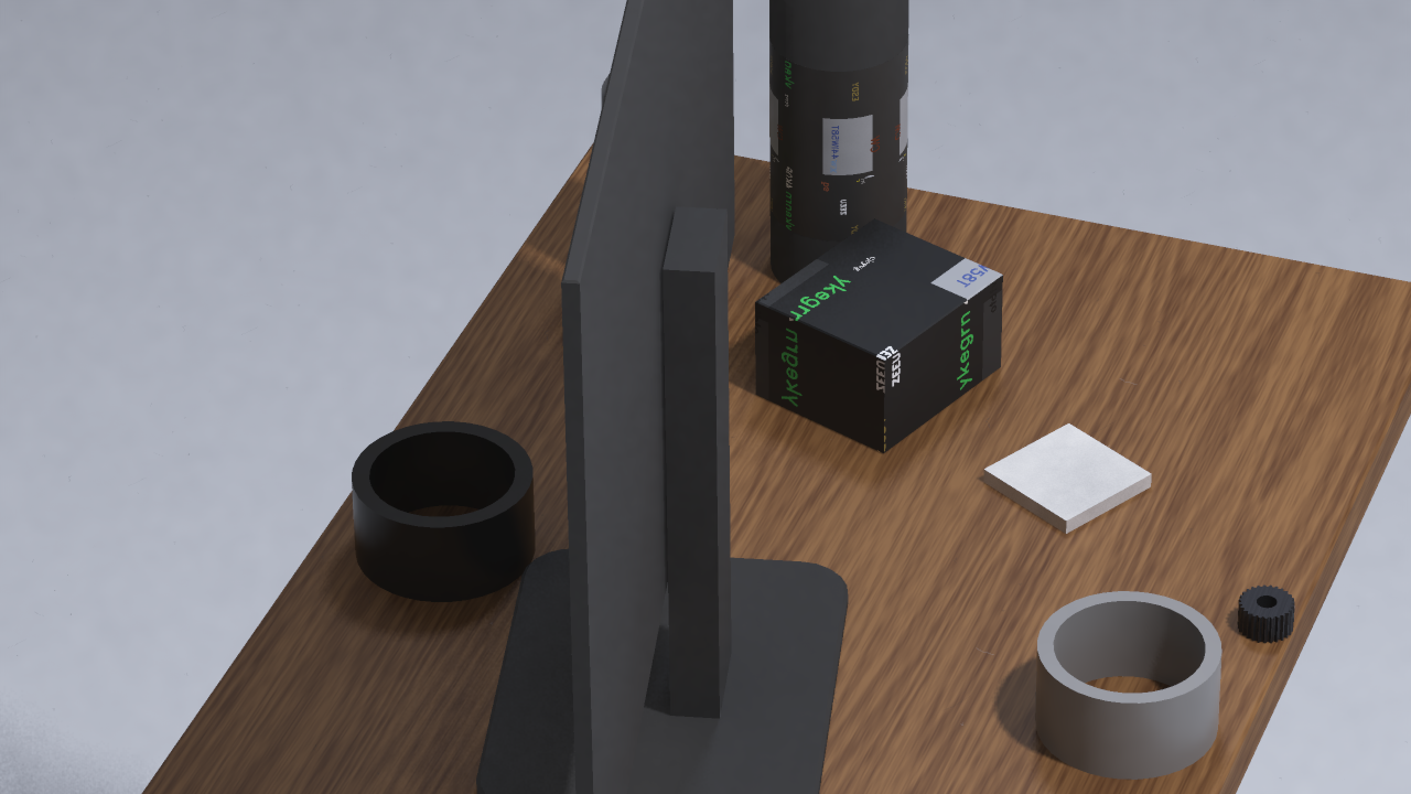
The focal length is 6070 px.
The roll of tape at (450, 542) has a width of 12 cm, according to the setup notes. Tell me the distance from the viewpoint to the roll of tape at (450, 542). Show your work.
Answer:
True span ≈ 12.0 cm (from the question)
Opposite edges: (353, 514), (533, 508)
Apparent span = √((533 - 353)² + (514 - 508)²) = 180 px
Distance from the camera = focal length × true span / apparent span = 6070 × 12.0 / 180 = 404.7 cm
